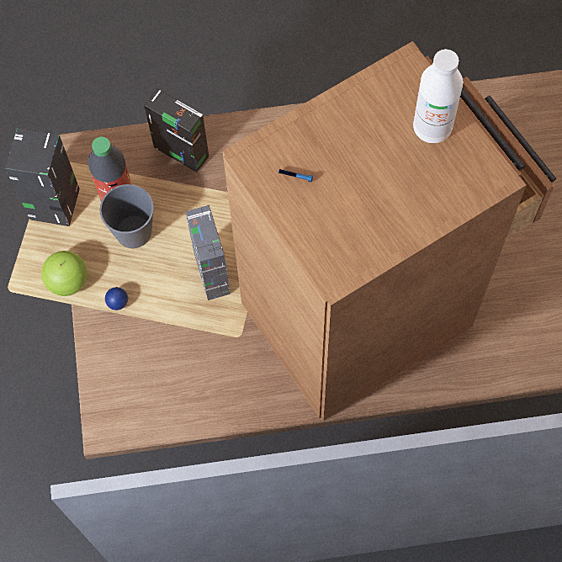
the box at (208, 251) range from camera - 205 cm
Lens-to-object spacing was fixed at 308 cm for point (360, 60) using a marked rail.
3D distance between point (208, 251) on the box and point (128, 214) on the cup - 27 cm
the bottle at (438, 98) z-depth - 158 cm
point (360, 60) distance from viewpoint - 308 cm
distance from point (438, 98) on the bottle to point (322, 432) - 131 cm
